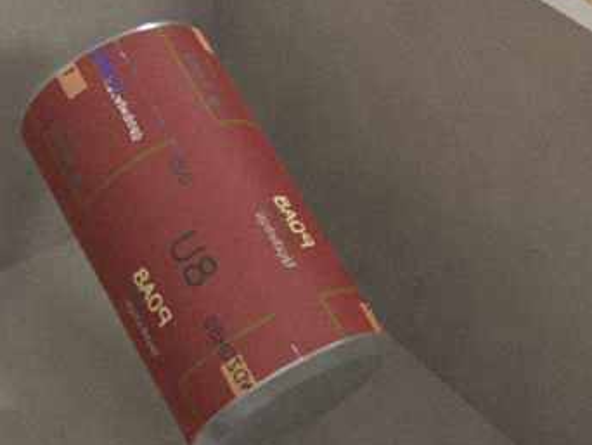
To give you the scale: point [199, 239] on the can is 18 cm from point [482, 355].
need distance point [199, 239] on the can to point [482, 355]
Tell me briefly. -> The answer is 18 cm.
